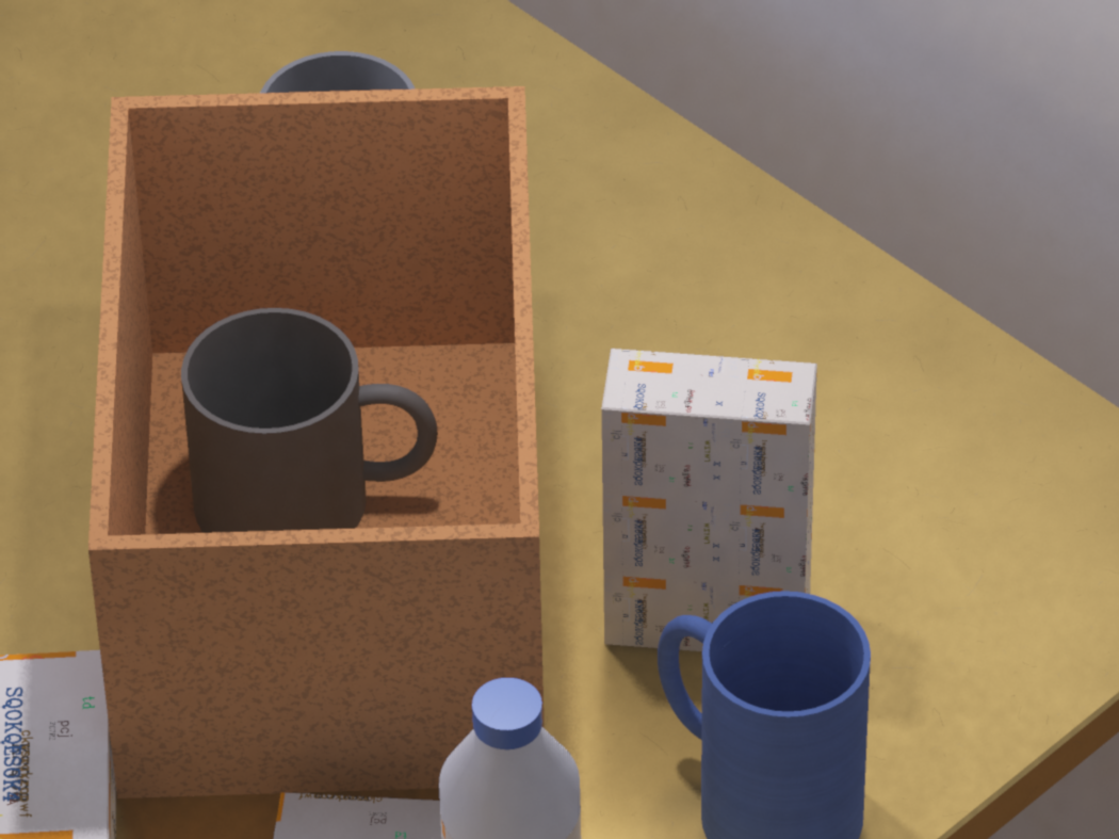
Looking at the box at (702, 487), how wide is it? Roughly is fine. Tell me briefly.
Roughly 0.1 m.

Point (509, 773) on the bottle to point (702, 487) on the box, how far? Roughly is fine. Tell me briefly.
Roughly 0.2 m in a straight line.

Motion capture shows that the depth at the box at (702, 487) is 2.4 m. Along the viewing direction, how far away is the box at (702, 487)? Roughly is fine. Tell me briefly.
Using the given value, 2.4 m.

